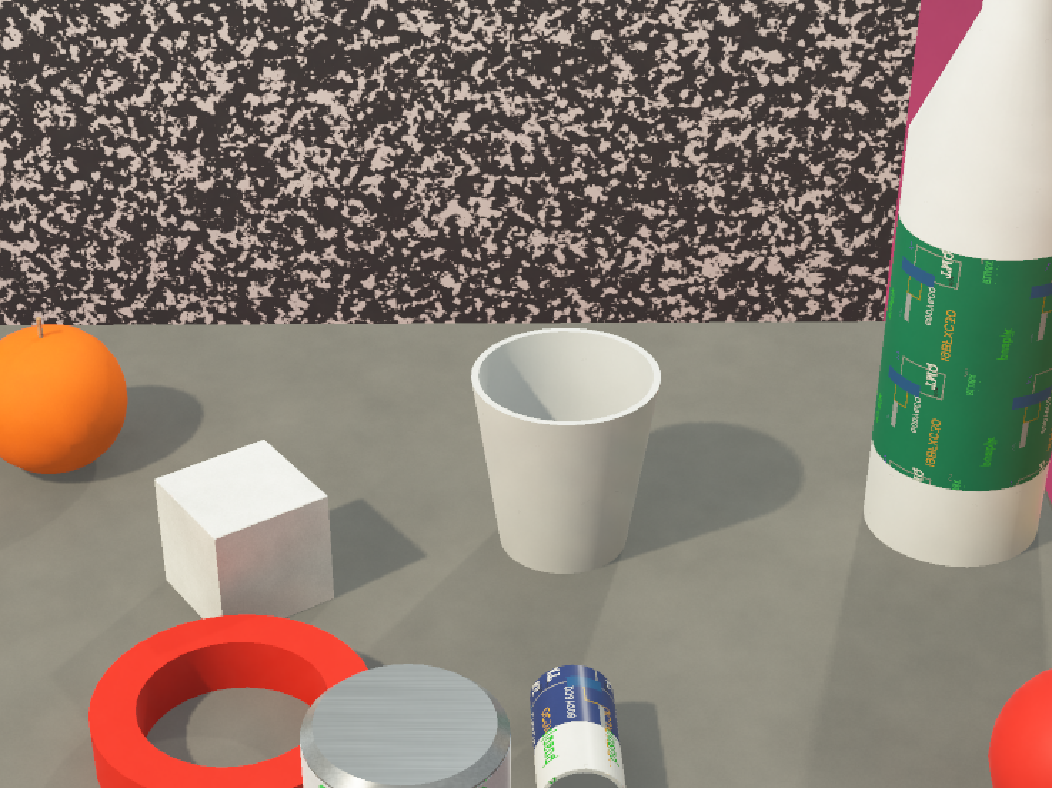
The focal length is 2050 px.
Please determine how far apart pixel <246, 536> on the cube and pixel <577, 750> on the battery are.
6.9in
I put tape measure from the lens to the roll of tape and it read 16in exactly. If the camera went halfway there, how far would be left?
8in
